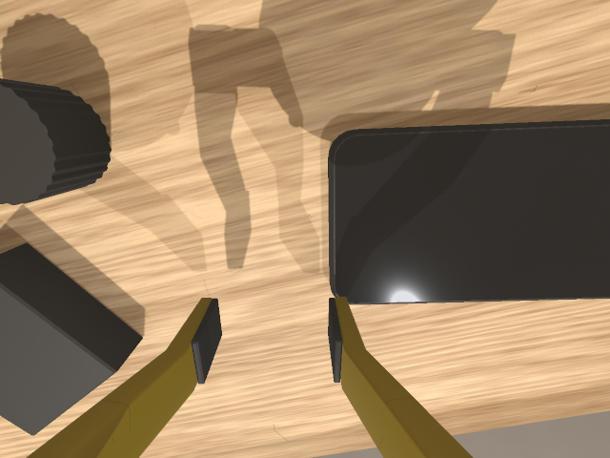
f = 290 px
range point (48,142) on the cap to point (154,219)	4.2 cm
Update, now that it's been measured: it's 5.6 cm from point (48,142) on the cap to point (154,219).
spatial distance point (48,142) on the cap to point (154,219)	5.6 cm
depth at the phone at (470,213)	14.1 cm
